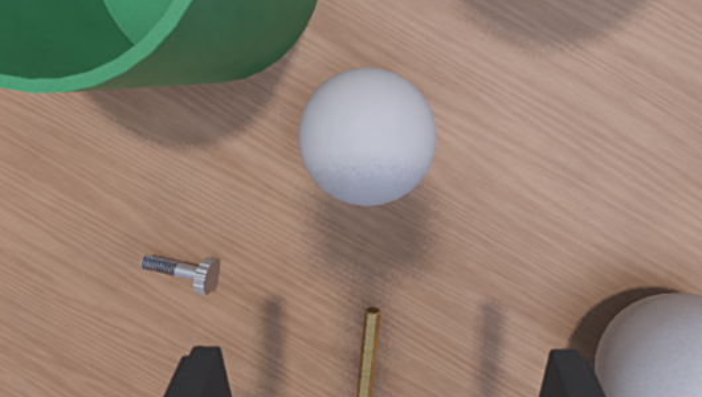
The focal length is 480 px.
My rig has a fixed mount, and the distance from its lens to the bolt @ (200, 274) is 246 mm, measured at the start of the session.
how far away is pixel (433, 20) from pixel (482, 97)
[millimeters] Roughly 41 mm.
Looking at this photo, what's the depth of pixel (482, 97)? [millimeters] Roughly 215 mm.
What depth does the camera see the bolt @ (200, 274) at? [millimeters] 246 mm.
